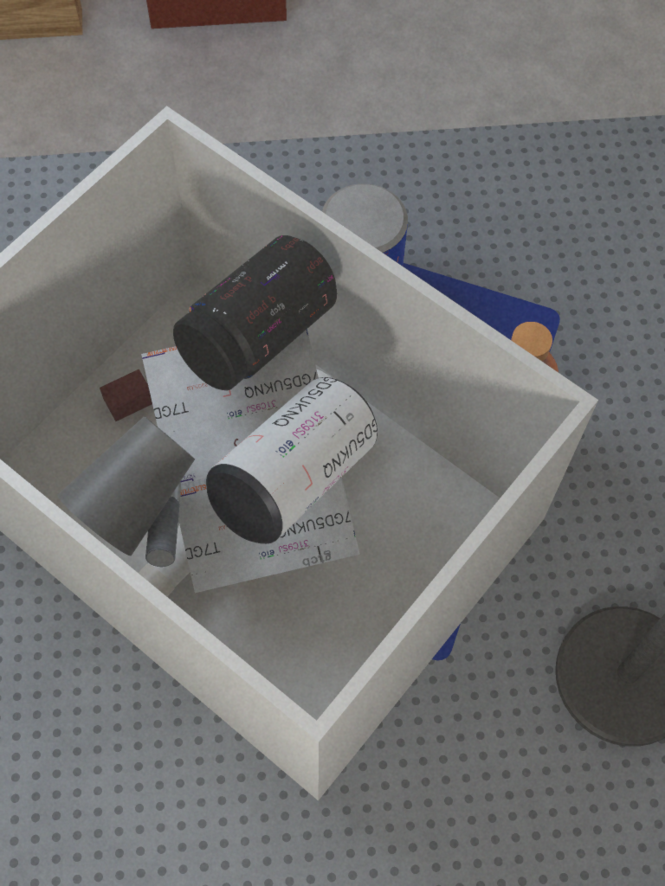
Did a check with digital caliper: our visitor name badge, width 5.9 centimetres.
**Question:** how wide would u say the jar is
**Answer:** About 6.5 centimetres

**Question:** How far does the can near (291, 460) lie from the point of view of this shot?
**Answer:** About 81.2 centimetres

